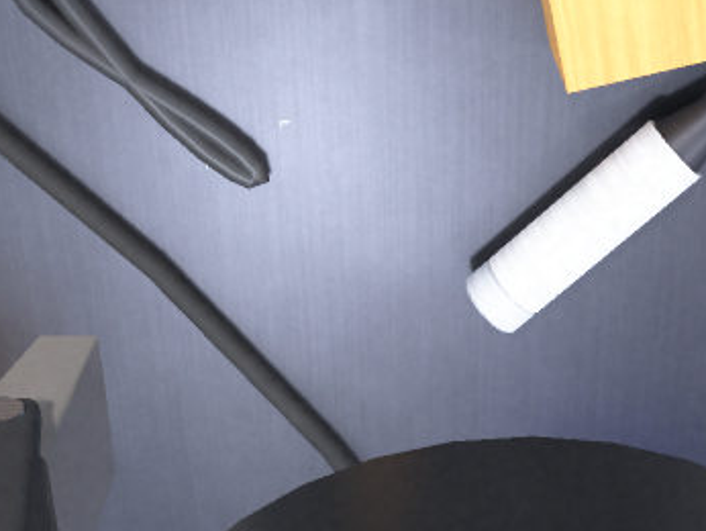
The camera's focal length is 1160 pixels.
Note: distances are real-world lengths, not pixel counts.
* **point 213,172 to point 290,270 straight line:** 3.3 cm.
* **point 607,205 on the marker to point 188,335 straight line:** 11.8 cm.
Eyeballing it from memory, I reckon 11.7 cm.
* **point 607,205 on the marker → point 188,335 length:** 11.8 cm.
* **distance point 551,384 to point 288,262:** 8.1 cm.
